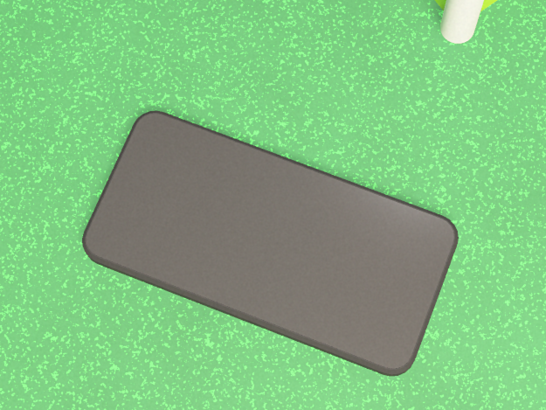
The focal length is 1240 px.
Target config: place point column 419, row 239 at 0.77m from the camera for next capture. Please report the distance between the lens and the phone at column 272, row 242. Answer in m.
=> Along the camera's viewing axis, the phone at column 272, row 242 is 0.505m out.
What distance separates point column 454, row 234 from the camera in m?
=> The camera is separated from point column 454, row 234 by 0.505m.
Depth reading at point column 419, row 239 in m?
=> The depth of point column 419, row 239 is 0.504m.
